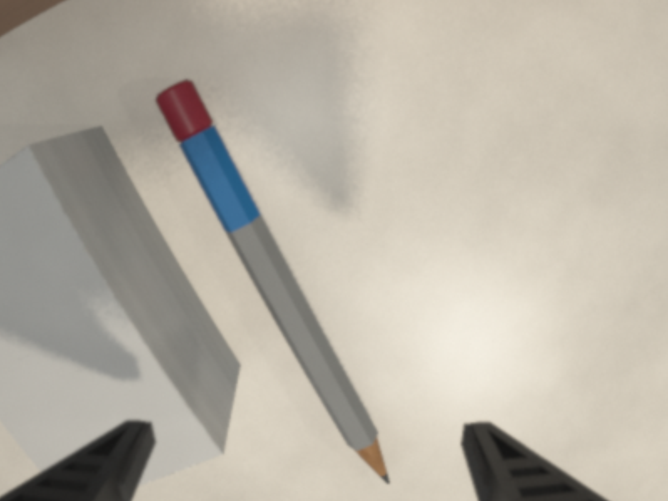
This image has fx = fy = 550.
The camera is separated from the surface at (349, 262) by 6 in.
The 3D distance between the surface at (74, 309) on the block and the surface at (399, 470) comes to 4.8 in.
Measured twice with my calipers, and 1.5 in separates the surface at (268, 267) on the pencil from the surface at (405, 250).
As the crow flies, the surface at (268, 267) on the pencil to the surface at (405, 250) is 1.5 in.
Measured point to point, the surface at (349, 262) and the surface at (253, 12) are 2.8 in apart.
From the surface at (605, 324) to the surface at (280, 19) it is 5.2 in.
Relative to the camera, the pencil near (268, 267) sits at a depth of 5.4 in.
